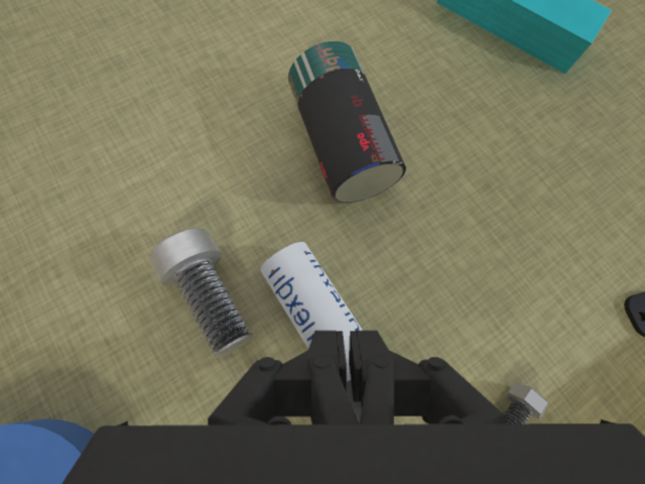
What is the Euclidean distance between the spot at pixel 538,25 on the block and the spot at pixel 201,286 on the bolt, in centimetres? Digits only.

20.4

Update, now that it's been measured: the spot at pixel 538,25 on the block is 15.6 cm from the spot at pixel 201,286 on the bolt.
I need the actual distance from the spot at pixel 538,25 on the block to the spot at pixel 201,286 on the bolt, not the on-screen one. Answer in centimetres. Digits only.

15.6

